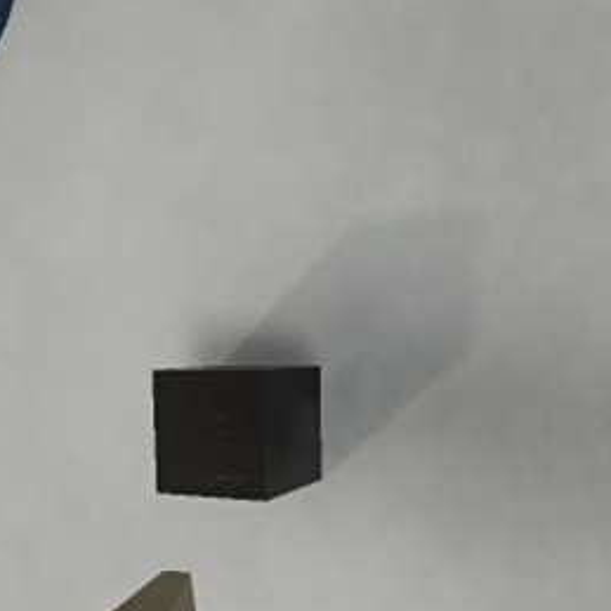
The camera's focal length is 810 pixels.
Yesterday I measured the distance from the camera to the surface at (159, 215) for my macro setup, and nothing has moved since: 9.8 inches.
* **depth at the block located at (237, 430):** 7.8 inches.
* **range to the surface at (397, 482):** 8.4 inches.
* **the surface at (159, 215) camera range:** 9.8 inches.
